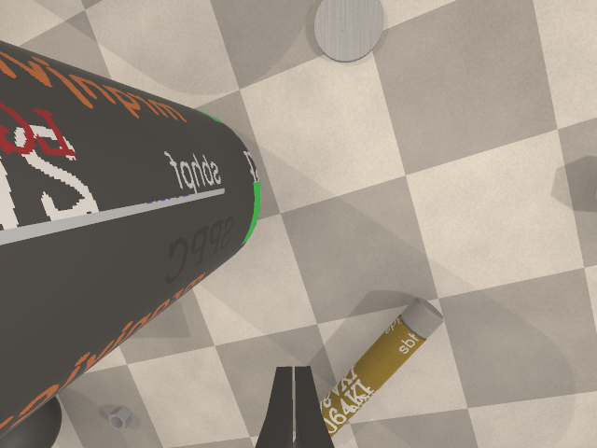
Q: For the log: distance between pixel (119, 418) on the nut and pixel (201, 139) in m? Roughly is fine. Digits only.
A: 0.16
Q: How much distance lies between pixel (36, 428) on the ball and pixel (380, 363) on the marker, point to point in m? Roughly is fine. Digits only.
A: 0.16
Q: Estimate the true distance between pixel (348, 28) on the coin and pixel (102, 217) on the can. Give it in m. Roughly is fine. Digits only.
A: 0.1
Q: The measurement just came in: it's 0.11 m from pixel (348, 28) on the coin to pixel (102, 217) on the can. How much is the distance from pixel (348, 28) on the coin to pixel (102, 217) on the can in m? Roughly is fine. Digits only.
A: 0.11
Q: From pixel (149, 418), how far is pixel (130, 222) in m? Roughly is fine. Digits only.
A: 0.17
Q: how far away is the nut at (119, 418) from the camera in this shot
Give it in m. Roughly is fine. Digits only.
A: 0.17
